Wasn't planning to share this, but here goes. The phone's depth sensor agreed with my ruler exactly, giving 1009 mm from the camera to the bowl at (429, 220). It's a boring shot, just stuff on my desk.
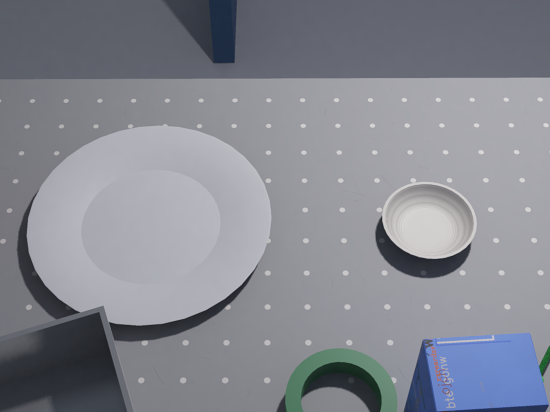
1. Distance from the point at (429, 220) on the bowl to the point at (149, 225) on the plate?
around 307 mm
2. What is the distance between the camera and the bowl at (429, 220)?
1009 mm
